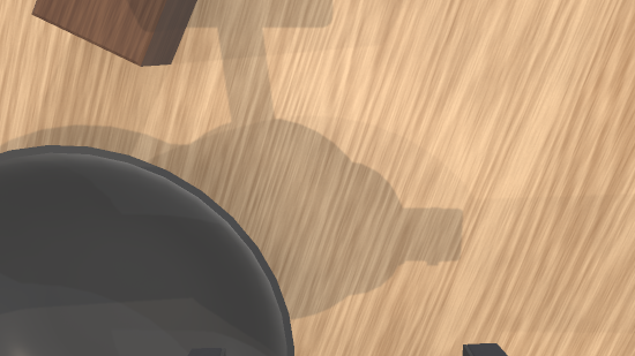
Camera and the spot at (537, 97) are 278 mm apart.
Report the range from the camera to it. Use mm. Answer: 278 mm
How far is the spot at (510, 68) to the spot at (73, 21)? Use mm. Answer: ~213 mm
